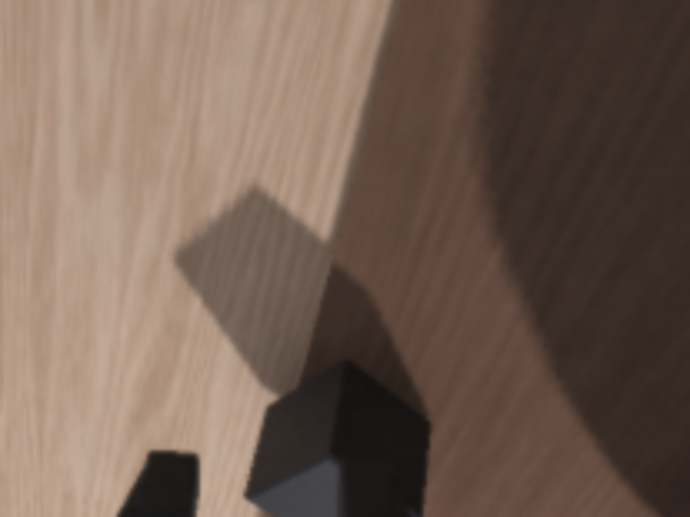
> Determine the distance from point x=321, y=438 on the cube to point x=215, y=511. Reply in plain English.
8.1 cm or so.
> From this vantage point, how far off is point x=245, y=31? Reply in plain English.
The depth is 14.1 cm.
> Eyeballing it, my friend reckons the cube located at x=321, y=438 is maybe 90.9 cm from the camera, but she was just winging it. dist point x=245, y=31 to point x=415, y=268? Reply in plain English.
Somewhere around 5.3 cm.
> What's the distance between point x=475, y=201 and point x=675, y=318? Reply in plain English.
I get 4.5 cm.
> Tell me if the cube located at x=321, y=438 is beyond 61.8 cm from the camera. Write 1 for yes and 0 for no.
0
